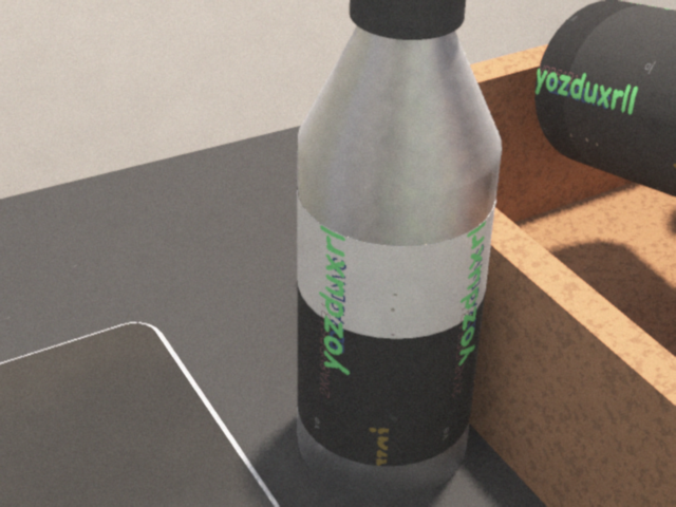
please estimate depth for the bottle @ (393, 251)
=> 32.2 cm.
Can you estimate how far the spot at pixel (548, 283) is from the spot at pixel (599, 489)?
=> 6.2 cm.
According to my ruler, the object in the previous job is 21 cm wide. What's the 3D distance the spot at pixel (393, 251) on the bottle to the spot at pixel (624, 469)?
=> 9 cm.
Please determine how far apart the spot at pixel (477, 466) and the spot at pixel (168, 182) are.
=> 20.5 cm.
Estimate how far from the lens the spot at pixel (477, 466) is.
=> 39.1 cm.
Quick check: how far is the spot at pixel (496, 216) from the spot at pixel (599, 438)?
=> 7.7 cm.
